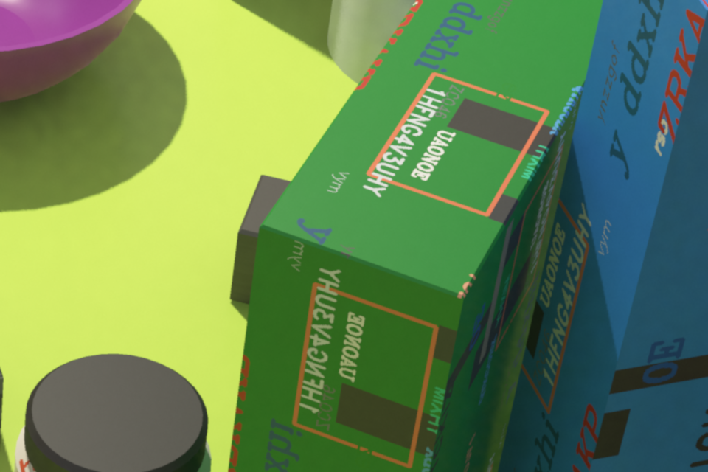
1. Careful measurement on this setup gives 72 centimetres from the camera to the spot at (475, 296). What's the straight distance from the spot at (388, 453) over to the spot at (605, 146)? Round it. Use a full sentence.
A string stretched from the spot at (388, 453) to the spot at (605, 146) would measure 11 centimetres.
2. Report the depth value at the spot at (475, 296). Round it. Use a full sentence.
Measured from the camera, the spot at (475, 296) is 72 centimetres away.
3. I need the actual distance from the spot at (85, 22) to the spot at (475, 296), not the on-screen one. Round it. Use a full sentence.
In the real scene, the spot at (85, 22) and the spot at (475, 296) are separated by 41 centimetres, point to point.
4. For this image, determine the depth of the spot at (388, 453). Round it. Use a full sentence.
Along the camera's viewing axis, the spot at (388, 453) is 75 centimetres out.
